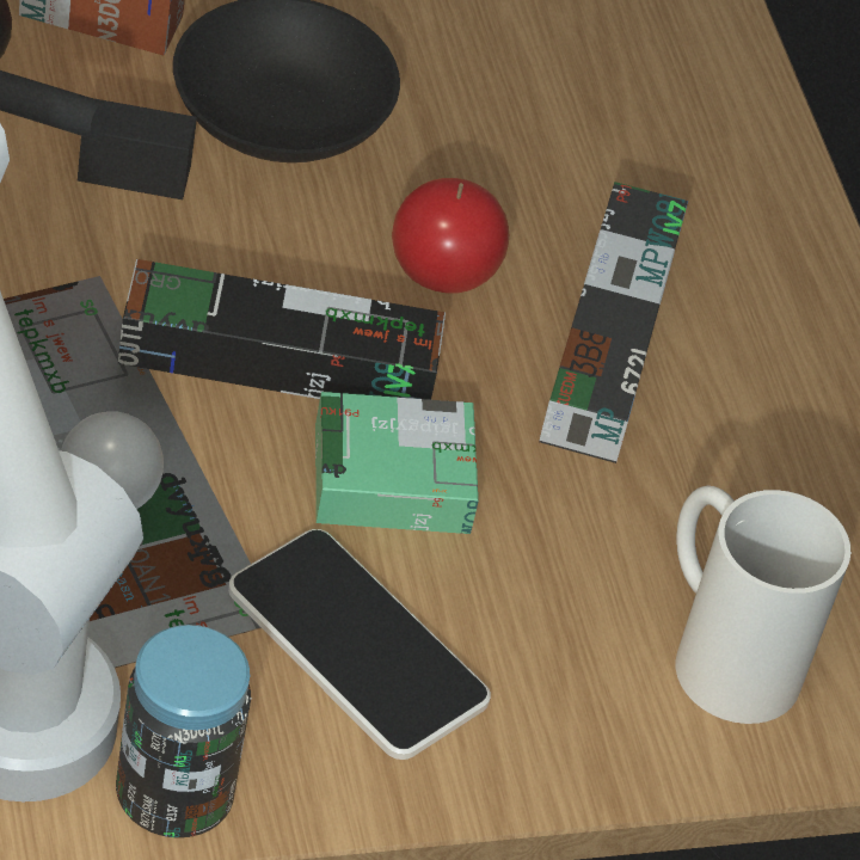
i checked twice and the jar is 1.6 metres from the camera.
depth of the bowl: 2 metres
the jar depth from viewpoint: 1.6 metres
